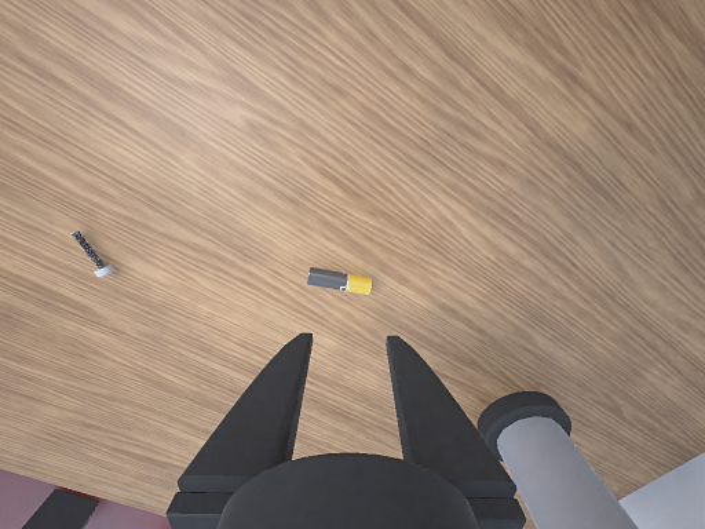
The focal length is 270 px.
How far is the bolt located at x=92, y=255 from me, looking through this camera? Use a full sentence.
The camera sees the bolt located at x=92, y=255 at a depth of 20.4 cm.

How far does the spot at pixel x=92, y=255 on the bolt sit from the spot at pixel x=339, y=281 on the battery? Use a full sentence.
The distance from the spot at pixel x=339, y=281 on the battery to the spot at pixel x=92, y=255 on the bolt is 18.6 cm.

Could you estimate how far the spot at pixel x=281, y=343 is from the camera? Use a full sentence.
The depth of the spot at pixel x=281, y=343 is 25 cm.

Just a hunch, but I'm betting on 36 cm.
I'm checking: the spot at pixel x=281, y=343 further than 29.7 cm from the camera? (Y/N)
N

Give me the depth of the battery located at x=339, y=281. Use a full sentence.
The camera sees the battery located at x=339, y=281 at a depth of 21 cm.

